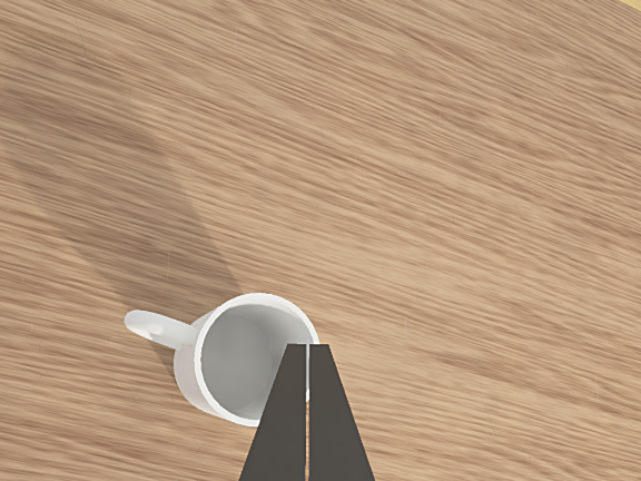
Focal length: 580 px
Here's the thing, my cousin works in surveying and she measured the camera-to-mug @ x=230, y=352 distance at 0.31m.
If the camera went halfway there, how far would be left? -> 0.155m.
